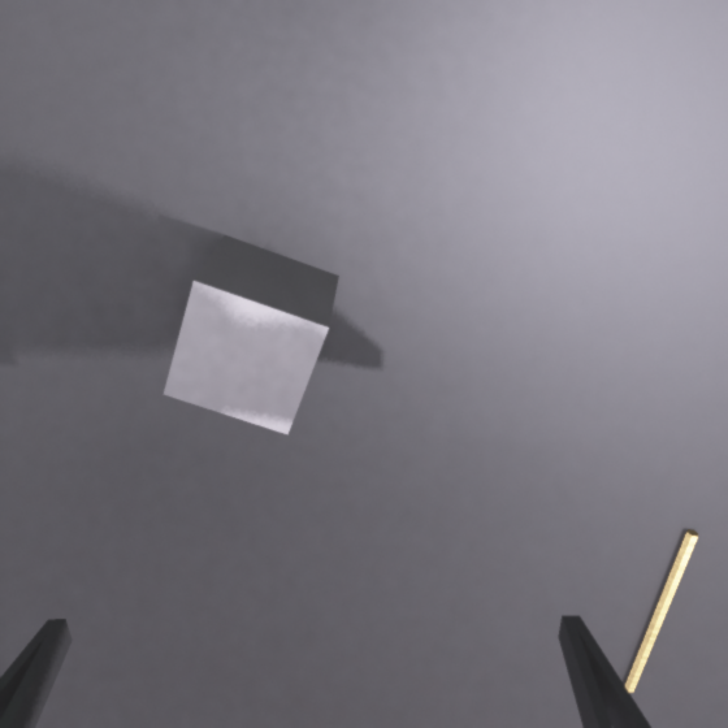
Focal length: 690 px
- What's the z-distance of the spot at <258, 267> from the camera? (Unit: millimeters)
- Approx. 149 mm.
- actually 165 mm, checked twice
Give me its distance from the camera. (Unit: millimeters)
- 165 mm.
